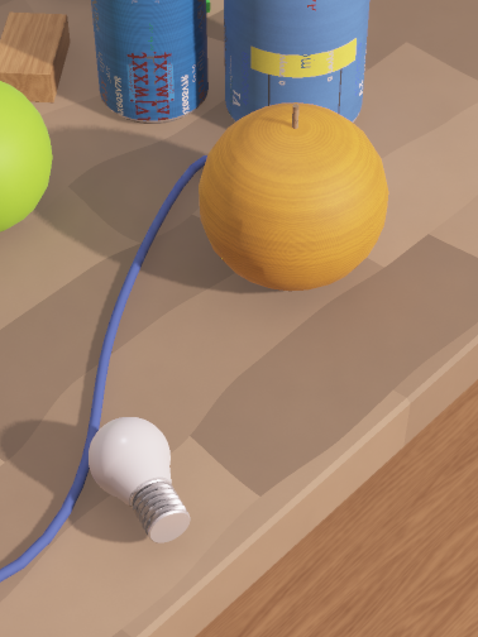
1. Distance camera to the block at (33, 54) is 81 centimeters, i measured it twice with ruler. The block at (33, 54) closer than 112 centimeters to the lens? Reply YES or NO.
YES
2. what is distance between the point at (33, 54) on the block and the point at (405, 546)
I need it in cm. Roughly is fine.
About 92 centimeters
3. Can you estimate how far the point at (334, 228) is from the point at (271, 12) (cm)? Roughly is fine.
About 14 centimeters
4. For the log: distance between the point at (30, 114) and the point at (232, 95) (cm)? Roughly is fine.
About 13 centimeters
